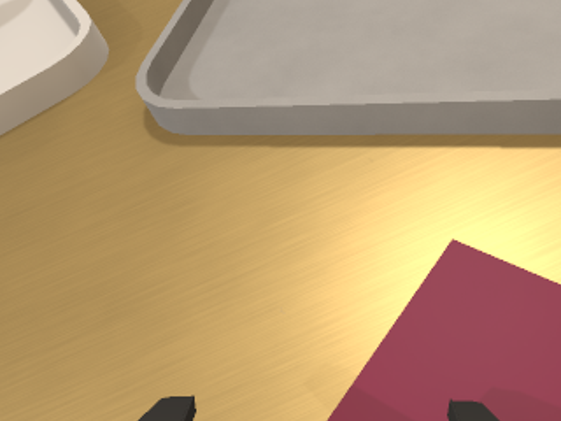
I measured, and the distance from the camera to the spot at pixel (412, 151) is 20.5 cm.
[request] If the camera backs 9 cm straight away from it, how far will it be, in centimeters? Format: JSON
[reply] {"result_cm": 29.5}
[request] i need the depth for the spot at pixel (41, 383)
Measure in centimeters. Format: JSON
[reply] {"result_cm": 18.3}
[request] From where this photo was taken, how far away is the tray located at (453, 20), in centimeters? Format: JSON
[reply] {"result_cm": 25.2}
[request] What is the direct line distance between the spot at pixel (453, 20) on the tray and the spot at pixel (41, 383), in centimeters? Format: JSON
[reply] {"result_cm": 25.8}
